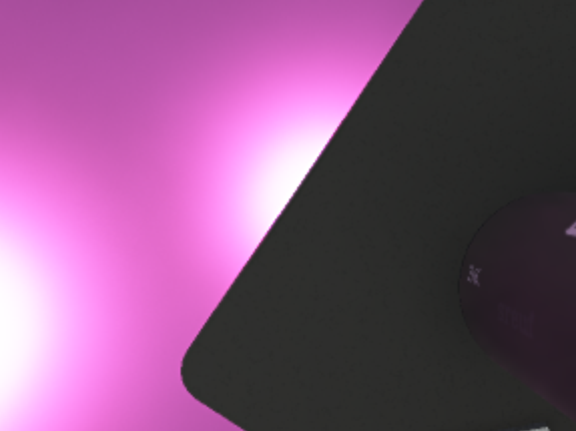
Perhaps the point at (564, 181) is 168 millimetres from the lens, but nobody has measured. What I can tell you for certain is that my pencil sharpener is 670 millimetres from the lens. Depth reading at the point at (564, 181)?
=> 202 millimetres
